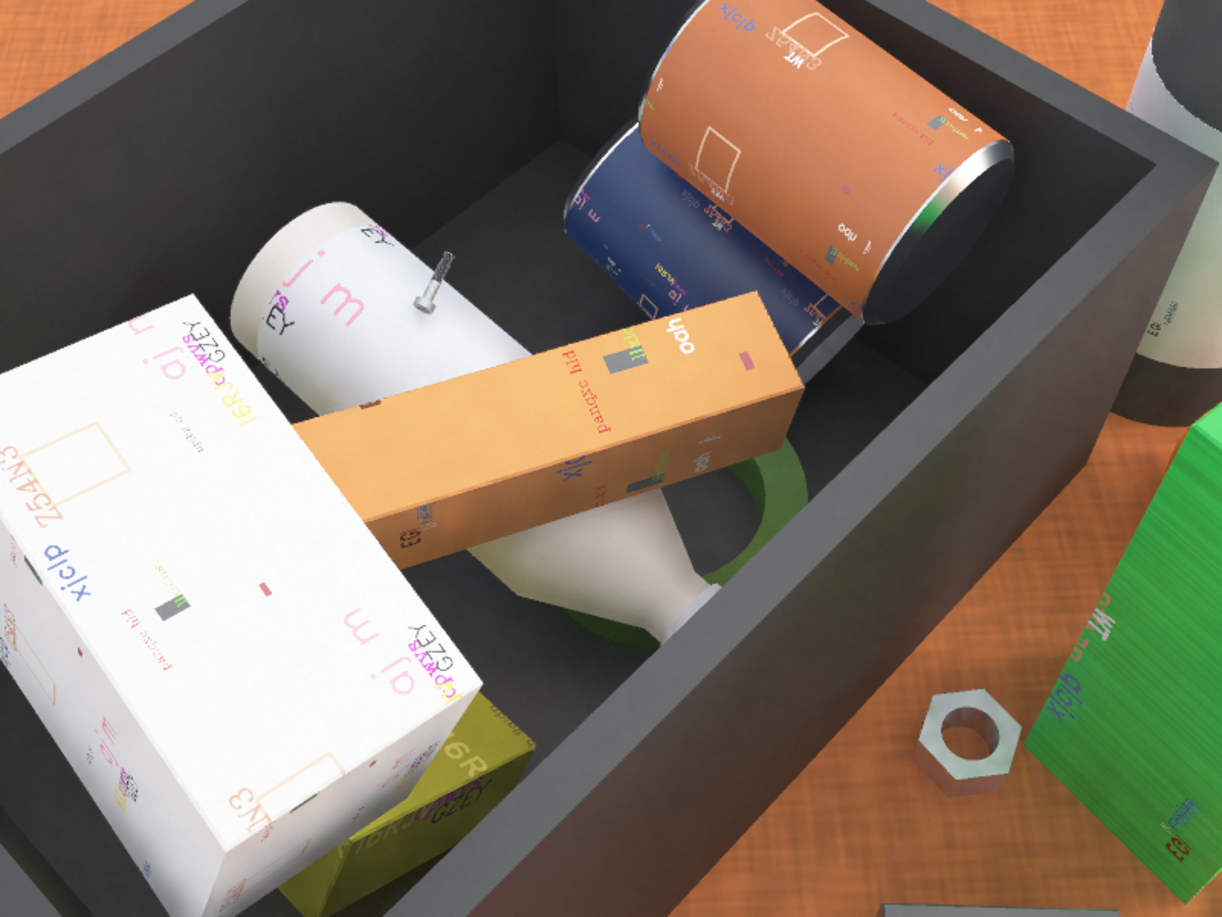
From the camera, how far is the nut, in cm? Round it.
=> 54 cm
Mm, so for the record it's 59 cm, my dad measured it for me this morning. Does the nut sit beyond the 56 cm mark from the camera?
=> yes
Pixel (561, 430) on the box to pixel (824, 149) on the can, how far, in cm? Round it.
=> 13 cm
